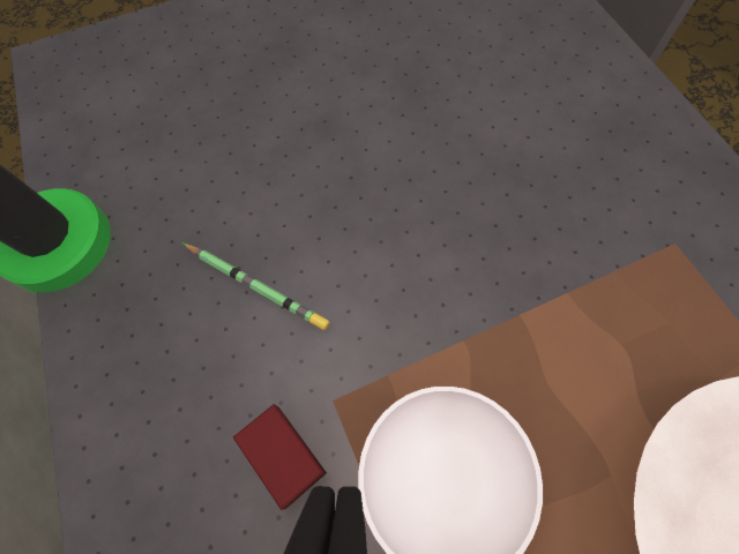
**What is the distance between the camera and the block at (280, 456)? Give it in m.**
0.304

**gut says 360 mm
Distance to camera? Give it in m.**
0.304

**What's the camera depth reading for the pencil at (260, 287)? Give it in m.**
0.365

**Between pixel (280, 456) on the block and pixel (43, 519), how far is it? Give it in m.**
0.578

